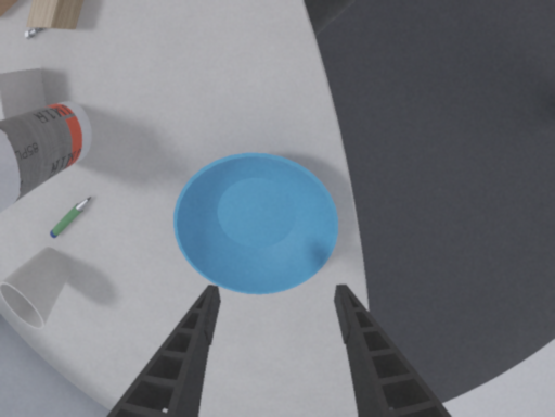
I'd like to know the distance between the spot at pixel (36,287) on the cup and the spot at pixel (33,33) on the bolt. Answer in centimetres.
about 26.3 centimetres
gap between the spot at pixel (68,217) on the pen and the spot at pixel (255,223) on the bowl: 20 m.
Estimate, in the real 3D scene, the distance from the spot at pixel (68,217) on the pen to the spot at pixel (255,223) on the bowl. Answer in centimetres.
That 20 m doesn't fit this picture. I'd estimate 20.3 centimetres.
